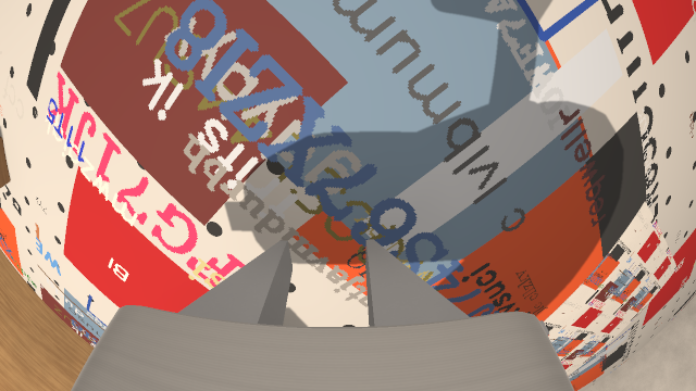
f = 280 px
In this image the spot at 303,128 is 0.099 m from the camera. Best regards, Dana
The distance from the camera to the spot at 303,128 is 0.099 m.
